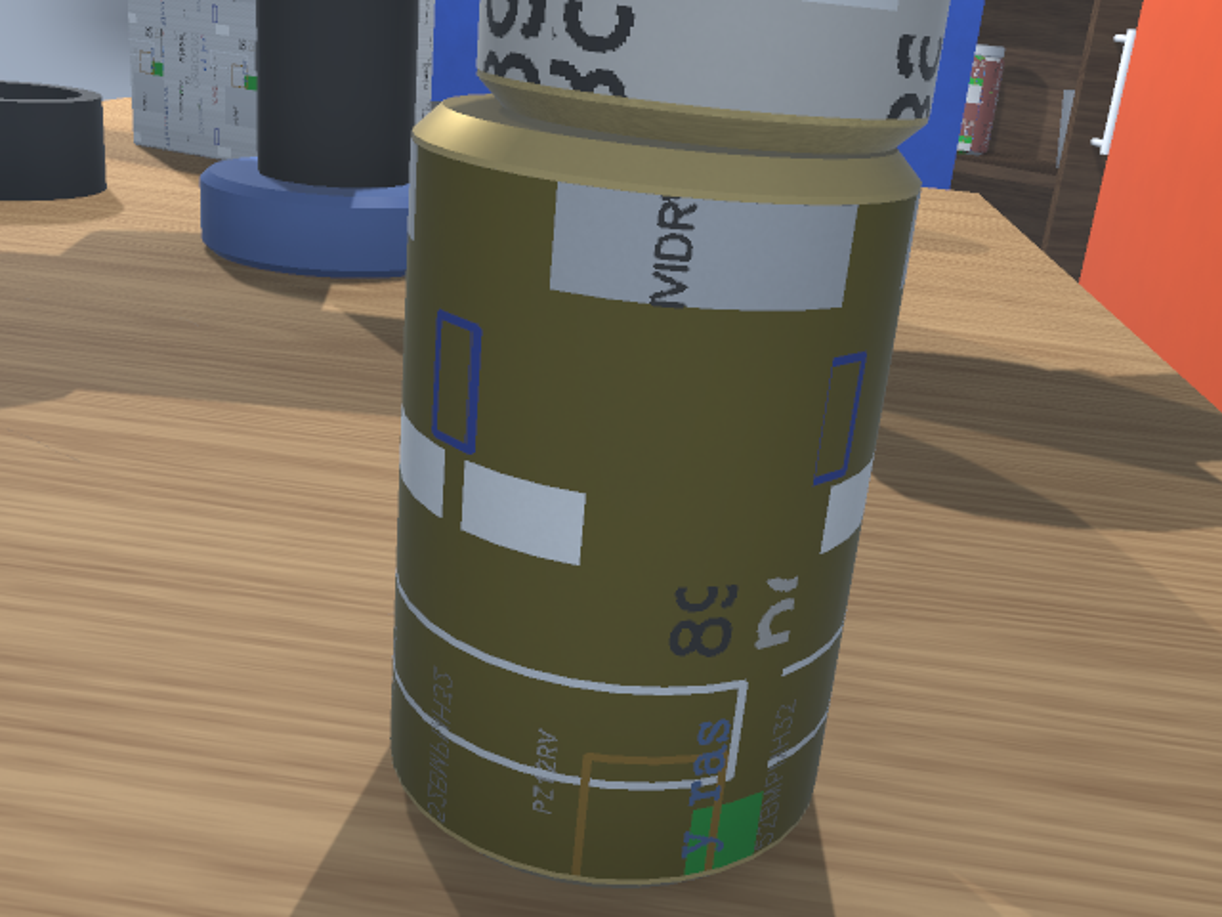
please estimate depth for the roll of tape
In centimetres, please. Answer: around 60.6 centimeters
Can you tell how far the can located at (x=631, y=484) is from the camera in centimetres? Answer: around 16.1 centimeters
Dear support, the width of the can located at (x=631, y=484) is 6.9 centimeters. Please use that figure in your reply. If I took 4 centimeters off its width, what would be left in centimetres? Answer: 2.9 centimeters
